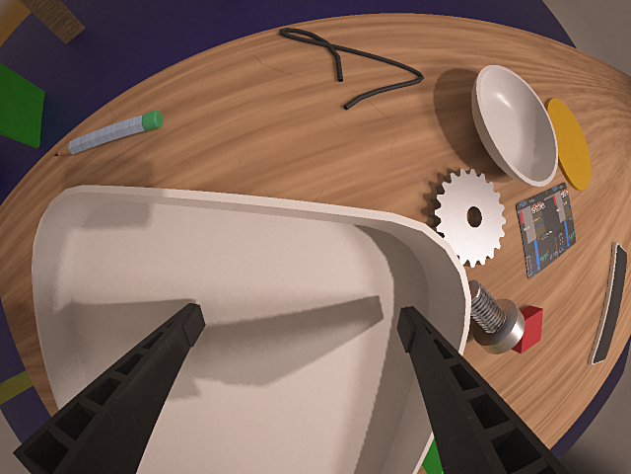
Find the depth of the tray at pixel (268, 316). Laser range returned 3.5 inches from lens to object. 3.5 inches.
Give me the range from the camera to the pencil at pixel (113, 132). 3.1 inches.
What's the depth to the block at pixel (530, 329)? 3.6 inches.
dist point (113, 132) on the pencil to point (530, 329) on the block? 8.8 inches.
